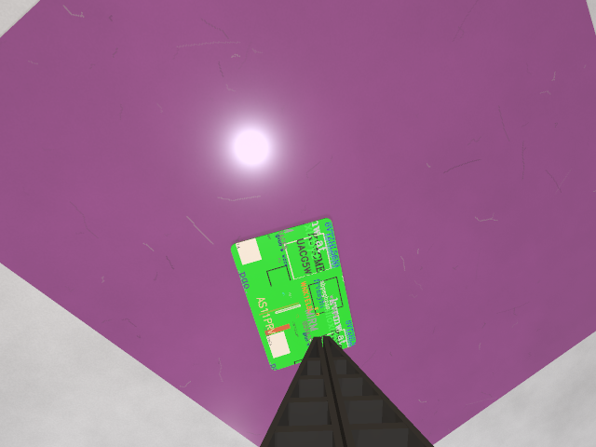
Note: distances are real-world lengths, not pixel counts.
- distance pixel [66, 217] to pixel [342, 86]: 139mm
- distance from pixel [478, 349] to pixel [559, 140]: 140mm
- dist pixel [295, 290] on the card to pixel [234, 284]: 34mm
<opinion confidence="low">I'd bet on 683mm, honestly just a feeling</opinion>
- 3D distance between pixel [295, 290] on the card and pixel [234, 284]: 34mm
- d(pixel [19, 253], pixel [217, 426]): 147mm
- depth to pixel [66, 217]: 141mm
